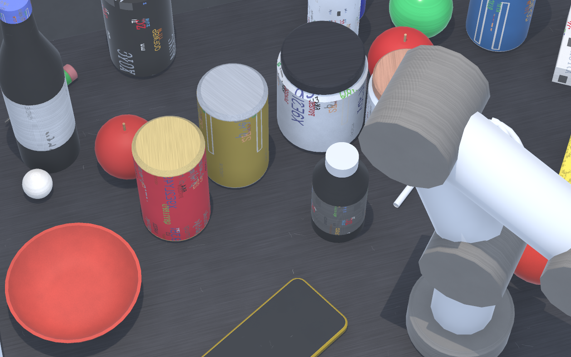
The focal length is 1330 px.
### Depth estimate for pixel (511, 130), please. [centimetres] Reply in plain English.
Roughly 134.1 cm.

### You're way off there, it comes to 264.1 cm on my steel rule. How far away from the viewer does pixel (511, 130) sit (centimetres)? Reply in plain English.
264.1 cm, as you mentioned.

